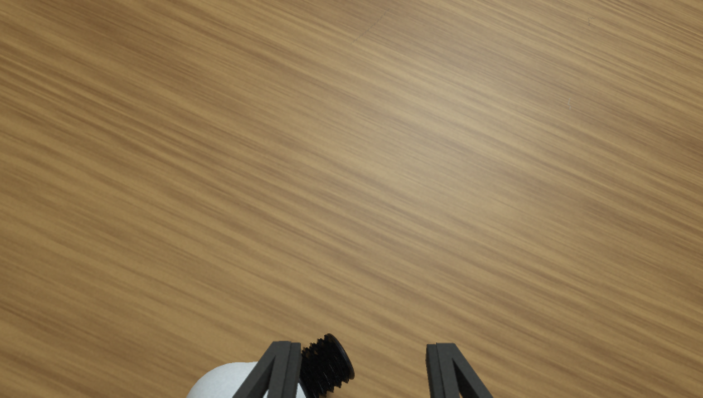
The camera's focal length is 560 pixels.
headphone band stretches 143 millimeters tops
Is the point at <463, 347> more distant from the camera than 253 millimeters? No.
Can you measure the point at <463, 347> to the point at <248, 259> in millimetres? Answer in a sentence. I get 84 millimeters.
